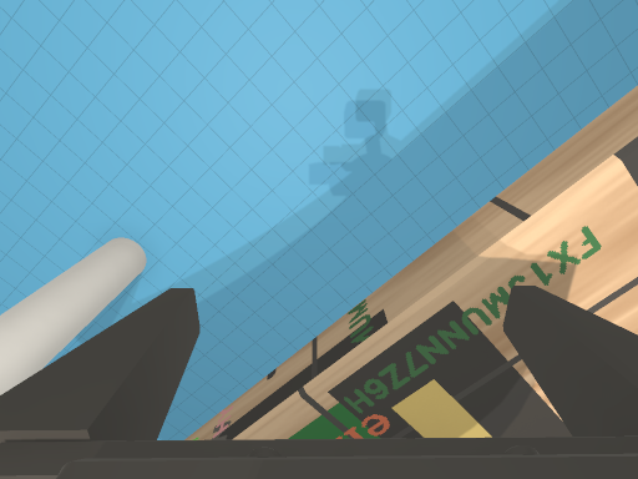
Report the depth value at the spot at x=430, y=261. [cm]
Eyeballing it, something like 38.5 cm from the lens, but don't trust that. Approx. 14.5 cm
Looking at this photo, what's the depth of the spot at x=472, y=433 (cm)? Approx. 15.2 cm
